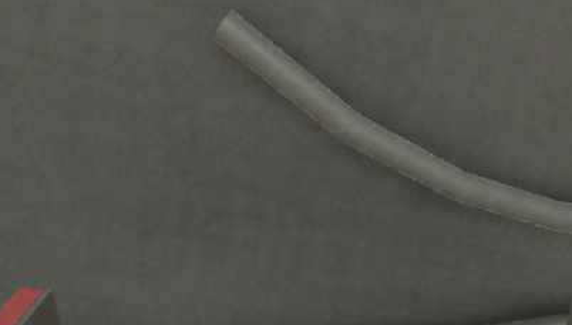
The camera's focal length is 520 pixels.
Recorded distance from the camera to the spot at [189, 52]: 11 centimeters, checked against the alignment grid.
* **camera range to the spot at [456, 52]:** 10.6 centimeters
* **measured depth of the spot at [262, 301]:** 13.5 centimeters
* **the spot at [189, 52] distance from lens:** 11 centimeters
